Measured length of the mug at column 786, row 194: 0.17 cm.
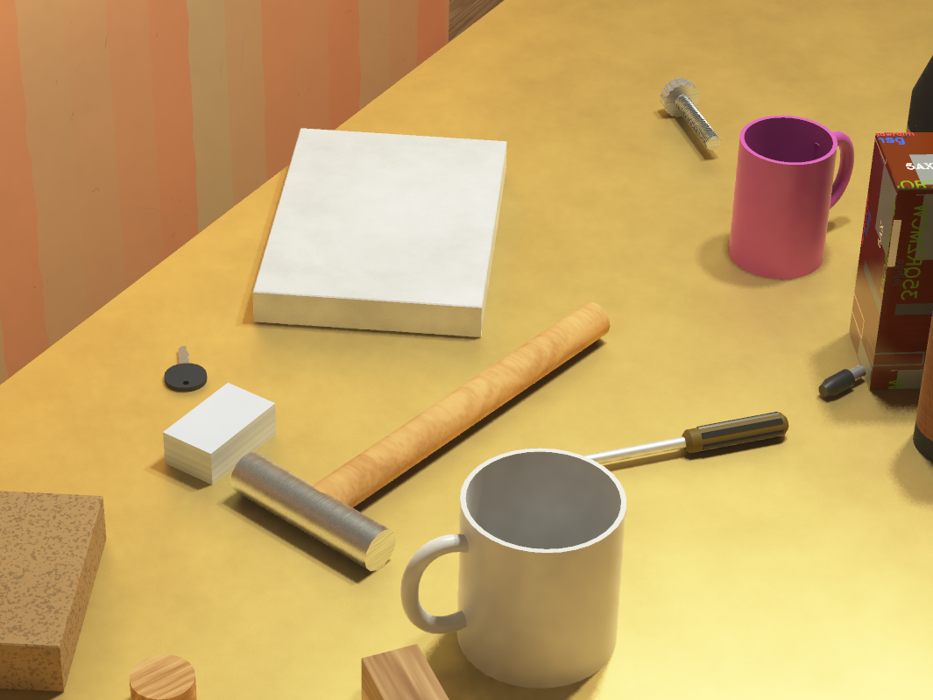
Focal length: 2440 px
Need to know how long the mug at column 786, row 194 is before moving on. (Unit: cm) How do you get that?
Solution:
0.17 cm can't be right, so I'll go by the picture.
Depth ≈ 169.4 cm
Opposite edges: (784, 278), (799, 117)
Size in the image = √((799 − 784)² + (278 − 117)²) = 162 px
Real size = depth × size in the image ÷ focal length = 169.4 × 162 ÷ 2440 = 11.2 cm
